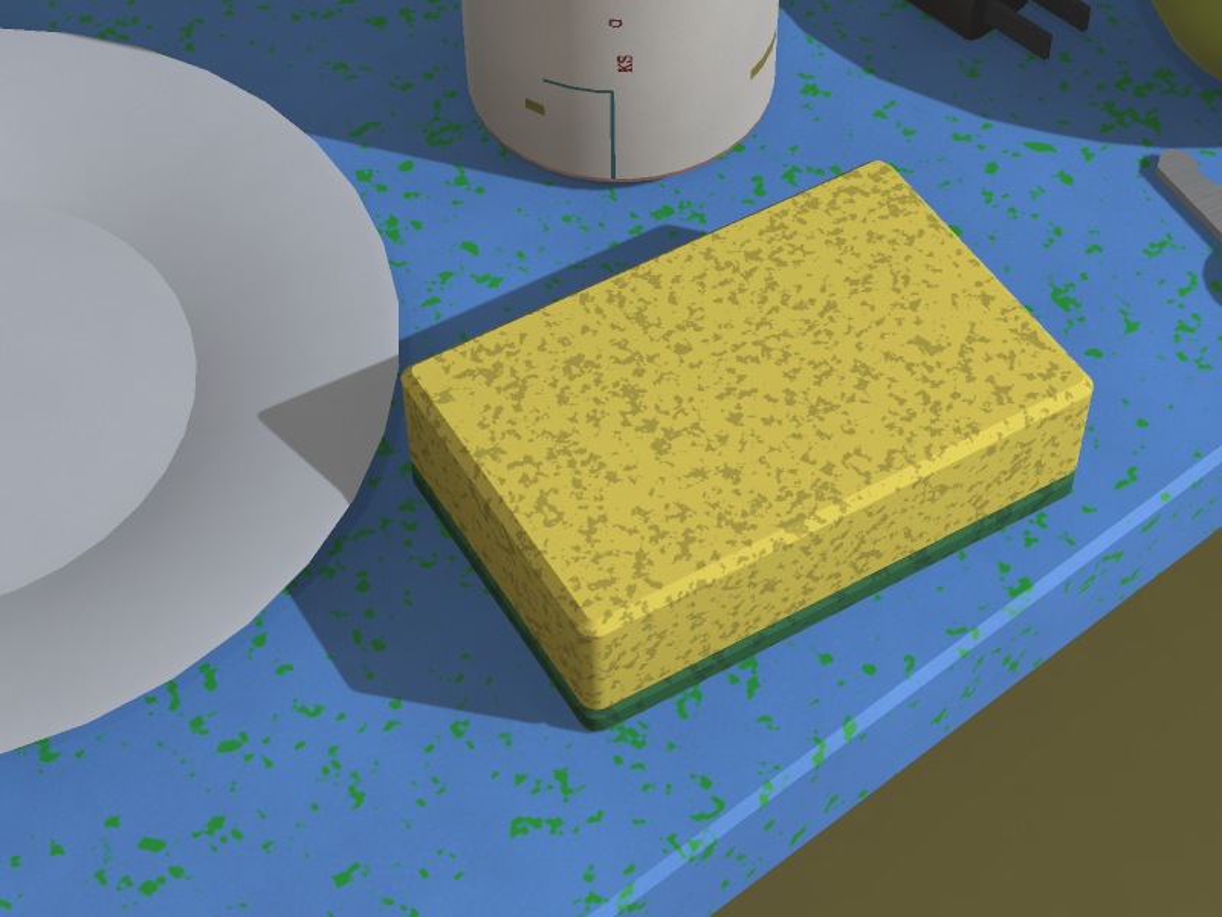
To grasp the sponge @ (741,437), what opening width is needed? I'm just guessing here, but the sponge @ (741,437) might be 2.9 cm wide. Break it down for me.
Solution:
Distance from the camera ~ 46.7 cm
Endpoints: (662, 254), (842, 609)
Apparent size = sqrt((842 - 662)**2 + (609 - 254)**2) = 398 px
Focal length ~ 2540 px
Actual size = distance from the camera * apparent size / focal length = 46.7 * 398 / 2540 = 7.3 cm
